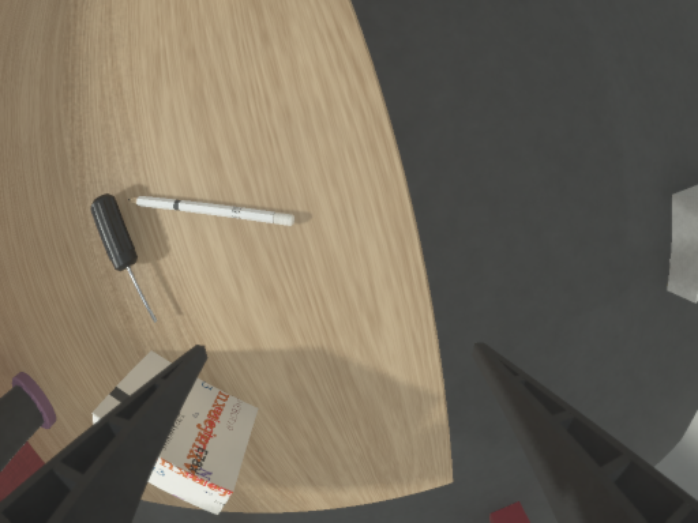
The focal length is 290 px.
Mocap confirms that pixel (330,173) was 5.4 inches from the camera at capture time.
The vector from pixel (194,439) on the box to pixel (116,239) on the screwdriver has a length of 4.5 inches.
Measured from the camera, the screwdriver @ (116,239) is 4.9 inches away.
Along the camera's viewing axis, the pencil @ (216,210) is 5.3 inches out.
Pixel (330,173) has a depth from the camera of 5.4 inches.
